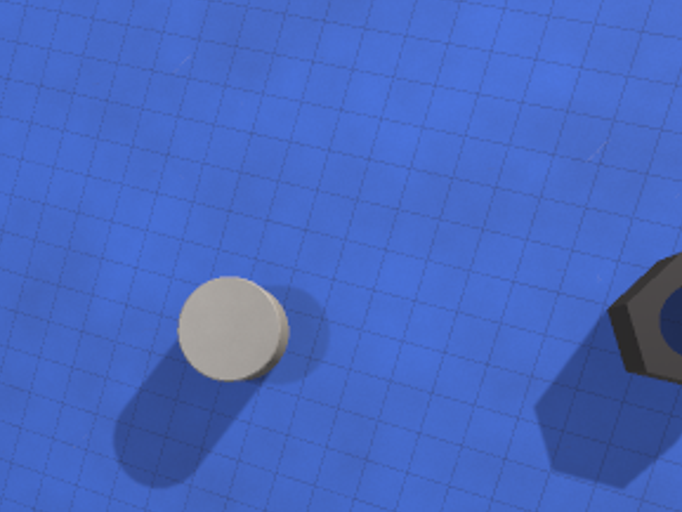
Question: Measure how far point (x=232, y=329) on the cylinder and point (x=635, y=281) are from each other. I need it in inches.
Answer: about 5.4 inches

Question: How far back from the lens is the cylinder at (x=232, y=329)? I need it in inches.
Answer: about 9.7 inches

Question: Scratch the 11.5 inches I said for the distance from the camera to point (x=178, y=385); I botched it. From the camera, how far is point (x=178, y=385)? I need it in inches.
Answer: about 10.6 inches

